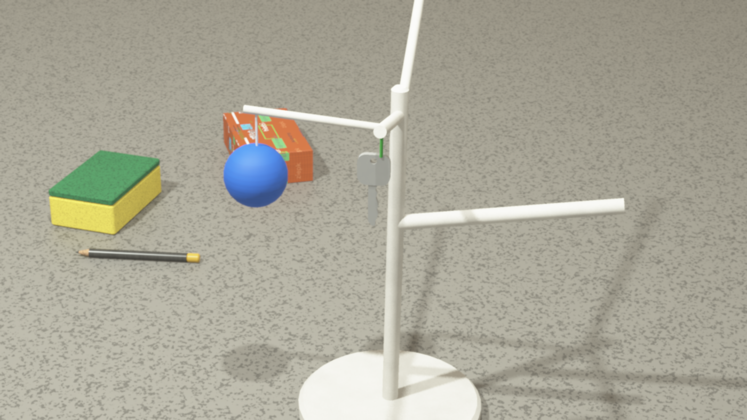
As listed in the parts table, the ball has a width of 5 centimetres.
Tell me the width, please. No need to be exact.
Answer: 5 centimetres.
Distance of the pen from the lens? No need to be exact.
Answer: 131 centimetres.
